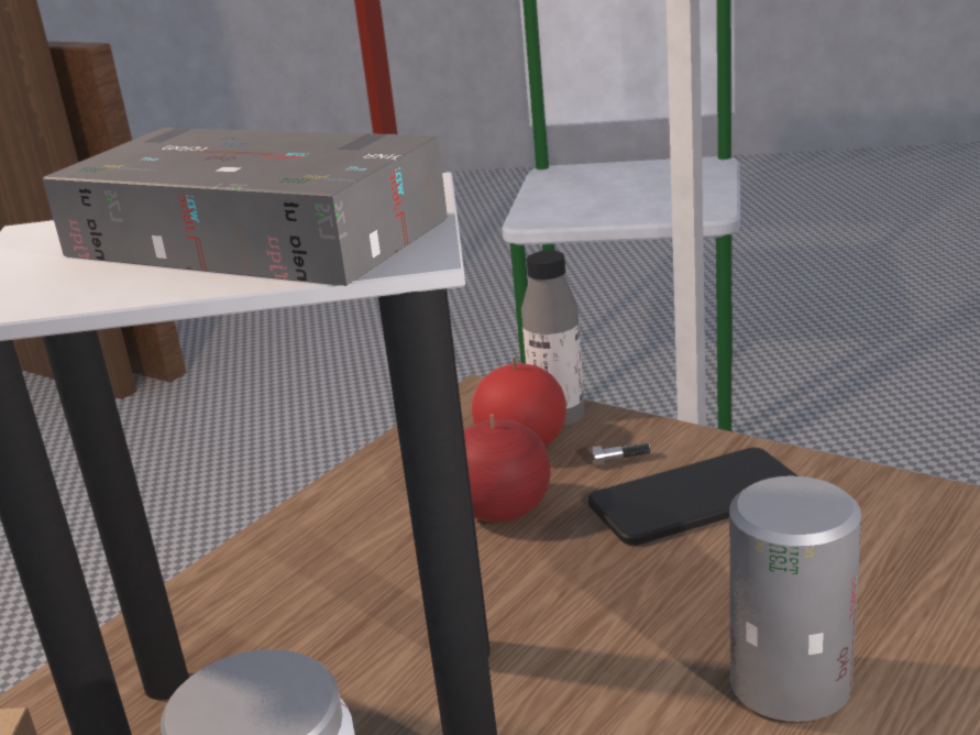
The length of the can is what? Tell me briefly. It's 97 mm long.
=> You said it's 97 mm.
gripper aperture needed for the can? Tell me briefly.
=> 47 mm wide.
